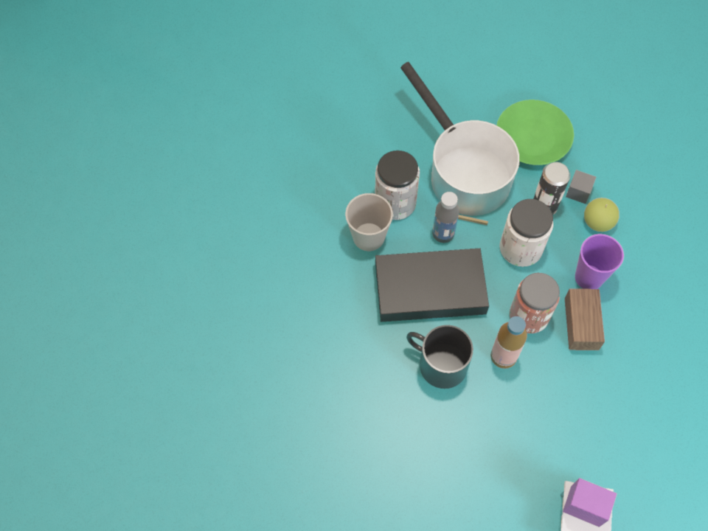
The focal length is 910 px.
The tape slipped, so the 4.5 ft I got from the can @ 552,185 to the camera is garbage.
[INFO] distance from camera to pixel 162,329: 5.8 ft
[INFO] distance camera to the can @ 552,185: 5.7 ft
